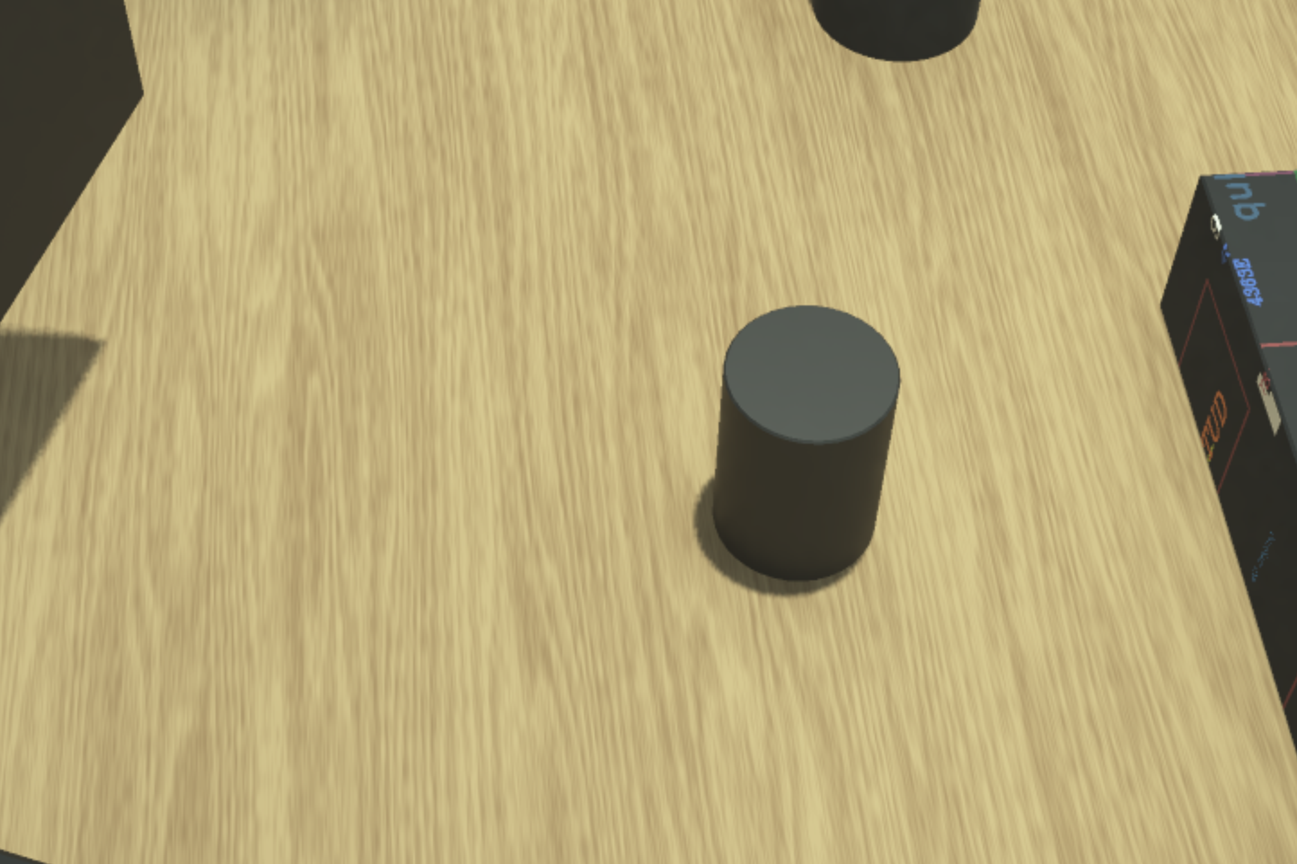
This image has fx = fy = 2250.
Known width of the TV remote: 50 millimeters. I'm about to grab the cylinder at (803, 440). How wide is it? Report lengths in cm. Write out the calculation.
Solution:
Distance from the camera ≈ 62.2 cm
Edge pixels: (719, 436), (888, 449)
Span in pixels = √((888 - 719)² + (449 - 436)²) = 169 px
Physical span = distance from the camera · span in pixels / focal length = 62.2 · 169 / 2250 = 4.7 cm
